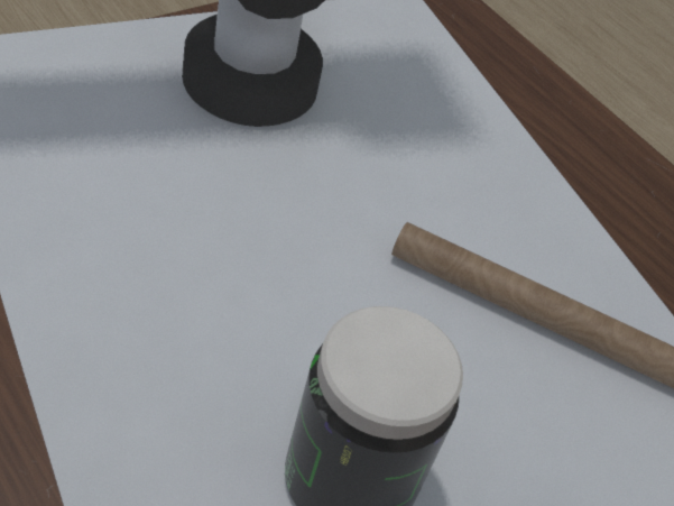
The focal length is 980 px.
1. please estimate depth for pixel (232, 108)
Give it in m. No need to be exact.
0.71
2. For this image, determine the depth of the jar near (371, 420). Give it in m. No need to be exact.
0.44
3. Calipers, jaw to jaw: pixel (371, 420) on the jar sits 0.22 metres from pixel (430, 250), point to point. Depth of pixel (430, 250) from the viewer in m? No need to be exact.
0.64
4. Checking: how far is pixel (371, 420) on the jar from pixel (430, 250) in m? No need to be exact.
0.22
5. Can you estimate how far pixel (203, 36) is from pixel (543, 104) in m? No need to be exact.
0.29
